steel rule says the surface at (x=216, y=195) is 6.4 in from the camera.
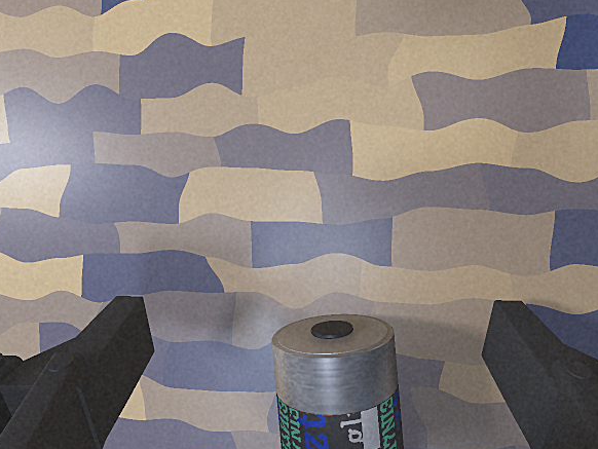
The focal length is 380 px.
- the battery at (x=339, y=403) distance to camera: 4.5 in
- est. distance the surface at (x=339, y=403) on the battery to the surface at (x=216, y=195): 3.7 in
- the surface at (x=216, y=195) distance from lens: 6.4 in
